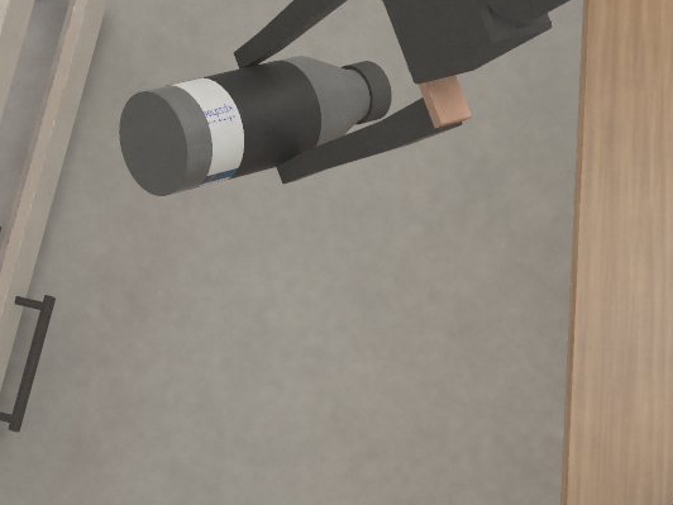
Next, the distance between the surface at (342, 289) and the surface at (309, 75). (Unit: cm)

129 cm

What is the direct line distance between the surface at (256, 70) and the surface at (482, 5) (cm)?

17 cm

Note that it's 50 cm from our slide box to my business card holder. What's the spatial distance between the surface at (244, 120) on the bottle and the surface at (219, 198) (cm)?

134 cm

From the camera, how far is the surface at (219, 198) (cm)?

264 cm

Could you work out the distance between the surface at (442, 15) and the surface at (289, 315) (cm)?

141 cm

